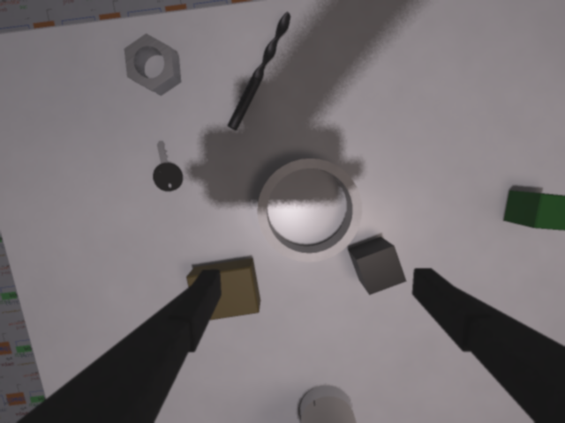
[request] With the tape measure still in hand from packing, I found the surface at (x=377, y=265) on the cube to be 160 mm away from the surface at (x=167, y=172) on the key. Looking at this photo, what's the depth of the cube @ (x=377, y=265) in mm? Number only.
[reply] 200
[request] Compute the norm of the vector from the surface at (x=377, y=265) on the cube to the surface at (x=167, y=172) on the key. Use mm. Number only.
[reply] 160
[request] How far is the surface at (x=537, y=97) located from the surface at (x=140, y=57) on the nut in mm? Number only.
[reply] 275
